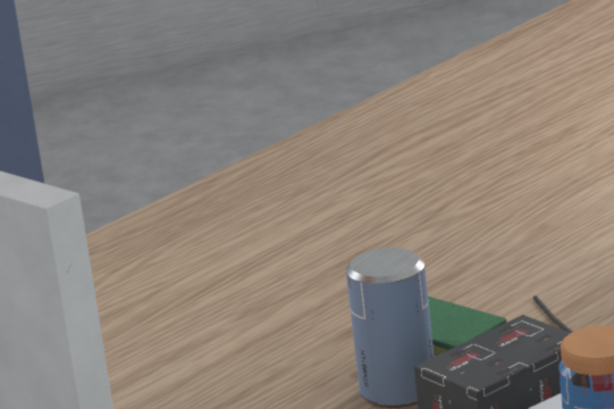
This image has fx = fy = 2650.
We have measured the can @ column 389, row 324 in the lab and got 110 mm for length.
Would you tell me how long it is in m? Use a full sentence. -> The span of the can @ column 389, row 324 along its longest direction is 0.11 m.
